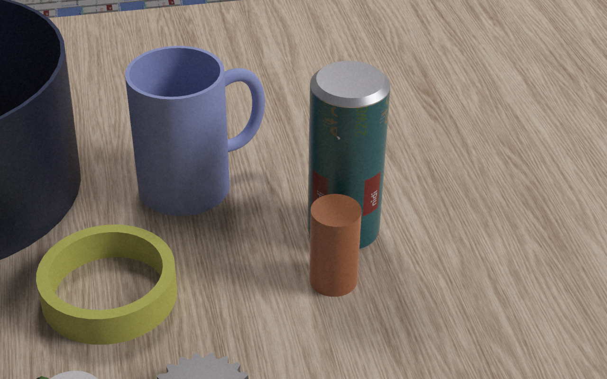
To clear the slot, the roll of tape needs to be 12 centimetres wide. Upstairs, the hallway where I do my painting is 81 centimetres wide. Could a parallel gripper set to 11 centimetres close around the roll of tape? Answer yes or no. yes
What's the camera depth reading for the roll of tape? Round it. Roughly 66 centimetres.
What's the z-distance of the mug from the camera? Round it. The mug sits about 72 centimetres away.
